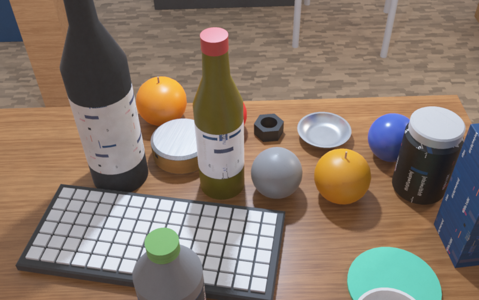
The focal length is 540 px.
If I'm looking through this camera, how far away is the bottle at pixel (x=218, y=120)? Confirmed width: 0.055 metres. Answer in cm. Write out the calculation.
Actual size = 5.5 cm (as stated)
Endpoints: (193, 114), (243, 112)
Size in the image = sqrt((243 - 193)^2 + (114 - 112)^2) = 50 px
Distance from the camera = focal length * actual size / size in the image = 540 * 5.5 / 50 = 59.4 cm
